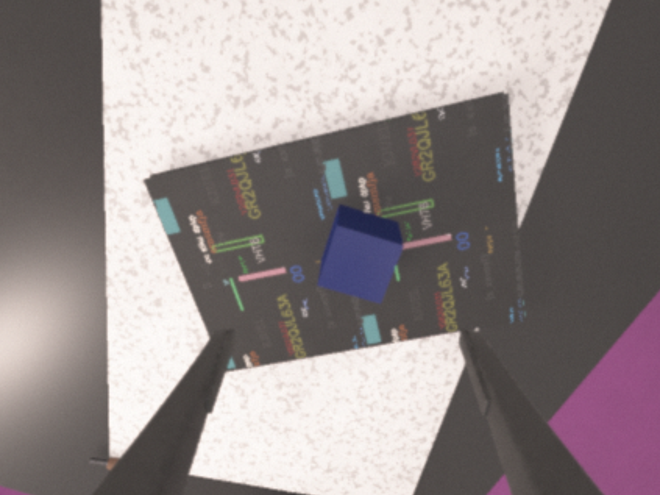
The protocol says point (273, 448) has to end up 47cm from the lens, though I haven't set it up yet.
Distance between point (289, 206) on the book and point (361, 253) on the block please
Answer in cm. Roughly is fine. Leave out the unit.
5

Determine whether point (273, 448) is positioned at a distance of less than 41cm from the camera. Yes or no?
Yes

